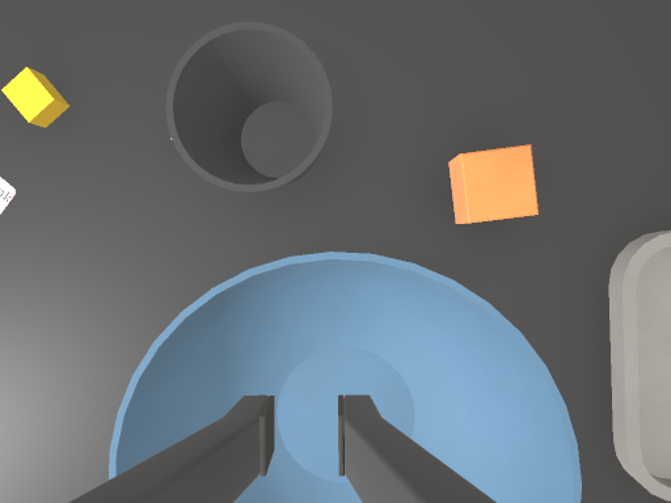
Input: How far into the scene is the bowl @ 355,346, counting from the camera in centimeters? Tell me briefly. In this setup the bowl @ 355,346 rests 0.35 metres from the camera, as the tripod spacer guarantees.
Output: 35 cm from the camera.
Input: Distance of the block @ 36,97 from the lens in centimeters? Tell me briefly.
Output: Depth: 34 cm.
